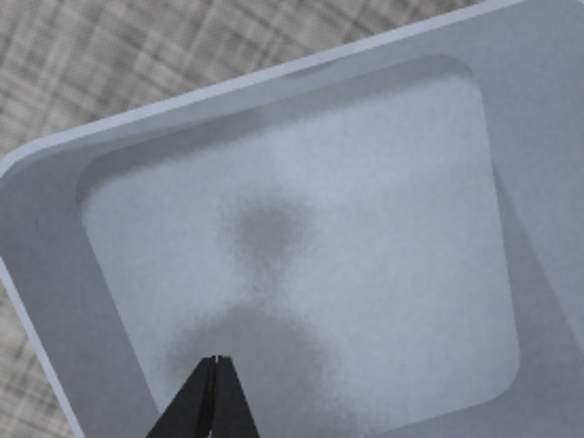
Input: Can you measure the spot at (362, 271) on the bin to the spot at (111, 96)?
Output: ~16.2 centimeters
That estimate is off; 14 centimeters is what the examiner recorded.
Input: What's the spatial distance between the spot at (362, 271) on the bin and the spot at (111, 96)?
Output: 14 centimeters
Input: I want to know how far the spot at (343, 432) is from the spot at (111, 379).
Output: ~12.7 centimeters
